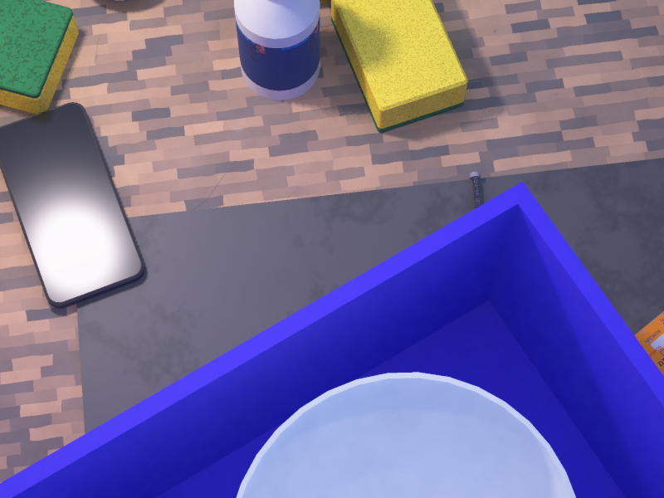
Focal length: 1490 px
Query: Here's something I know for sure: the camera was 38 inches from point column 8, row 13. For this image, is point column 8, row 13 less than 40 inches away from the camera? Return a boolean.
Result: True
